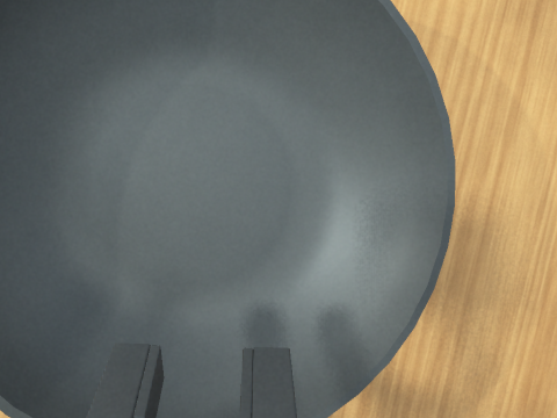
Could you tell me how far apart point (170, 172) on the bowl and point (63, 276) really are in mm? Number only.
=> 49
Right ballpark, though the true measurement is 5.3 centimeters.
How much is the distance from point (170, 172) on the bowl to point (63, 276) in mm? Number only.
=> 53
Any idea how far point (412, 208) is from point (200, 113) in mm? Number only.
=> 87
